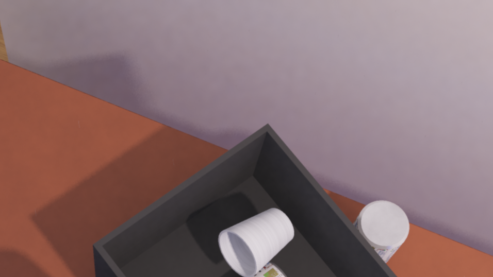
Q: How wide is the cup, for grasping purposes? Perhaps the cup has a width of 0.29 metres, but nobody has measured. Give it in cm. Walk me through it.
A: Depth ~ 144.8 cm
Edges: (240, 222), (273, 256)
Apparent span = sqrt((273 - 240)**2 + (256 - 222)**2) = 47 px
Focal length ~ 1050 px
True span = depth * apparent span / focal length = 144.8 * 47 / 1050 = 6.5 cm
